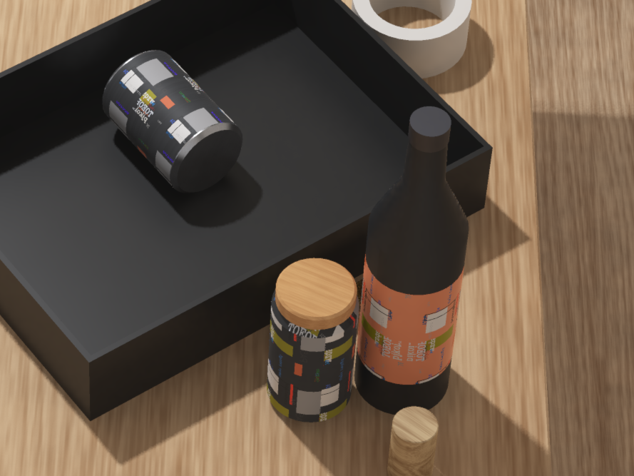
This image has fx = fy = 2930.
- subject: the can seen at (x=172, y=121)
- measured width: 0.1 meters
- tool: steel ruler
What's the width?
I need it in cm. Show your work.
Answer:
Real span ≈ 10.0 cm (your figure)
Answer: 10.0 cm
